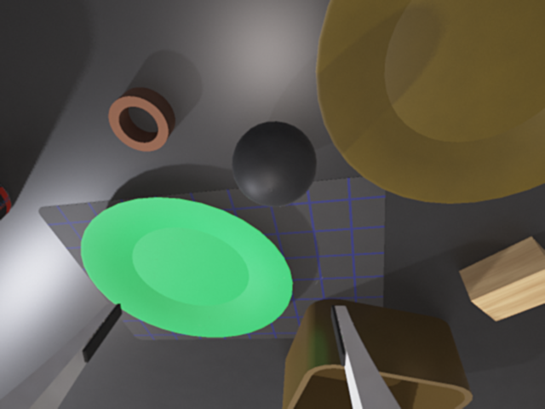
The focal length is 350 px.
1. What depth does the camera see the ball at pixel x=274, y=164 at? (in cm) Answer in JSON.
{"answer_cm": 24.2}
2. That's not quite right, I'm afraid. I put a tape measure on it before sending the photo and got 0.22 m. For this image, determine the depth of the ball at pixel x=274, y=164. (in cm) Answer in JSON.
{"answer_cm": 22}
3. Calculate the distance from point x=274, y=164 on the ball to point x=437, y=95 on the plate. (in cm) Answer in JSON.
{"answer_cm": 12}
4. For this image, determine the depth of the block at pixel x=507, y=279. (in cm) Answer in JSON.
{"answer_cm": 30.2}
